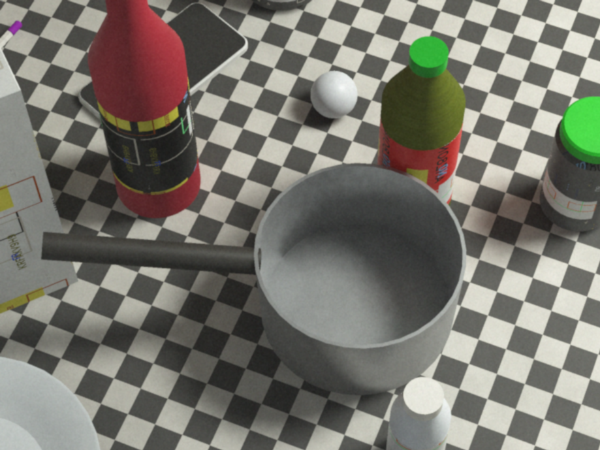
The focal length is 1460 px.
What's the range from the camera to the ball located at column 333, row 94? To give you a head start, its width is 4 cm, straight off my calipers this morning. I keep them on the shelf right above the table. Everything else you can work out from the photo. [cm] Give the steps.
Actual size = 4.0 cm (your figure)
Edges: (311, 94), (356, 94)
Size in the image = 356 - 311 = 45 px
Depth = focal length * actual size / size in the image = 1460 * 4.0 / 45 = 129.8 cm
